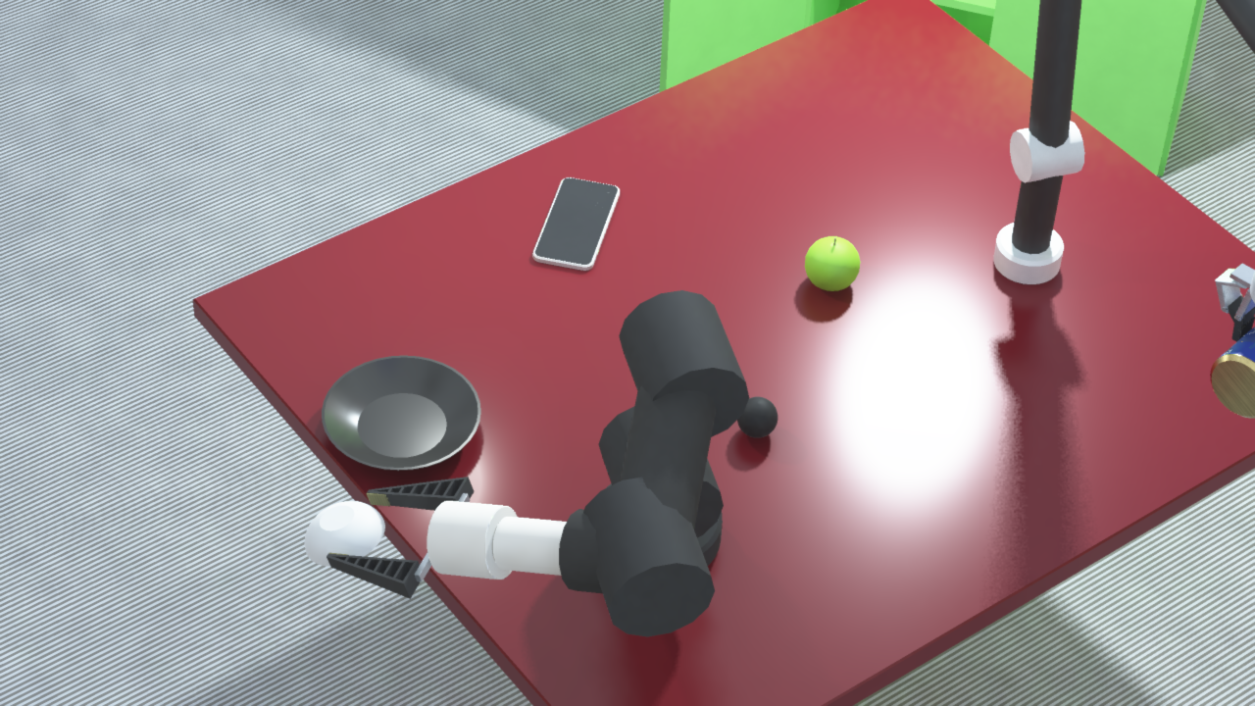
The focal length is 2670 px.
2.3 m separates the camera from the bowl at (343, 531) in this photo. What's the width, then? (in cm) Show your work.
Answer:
Depth ≈ 230.0 cm (from the question)
Edges: (305, 543), (382, 519)
Apparent span = √((382 - 305)² + (543 - 519)²) = 81 px
Physical span = depth · apparent span / focal length = 230.0 · 81 / 2670 = 7.0 cm
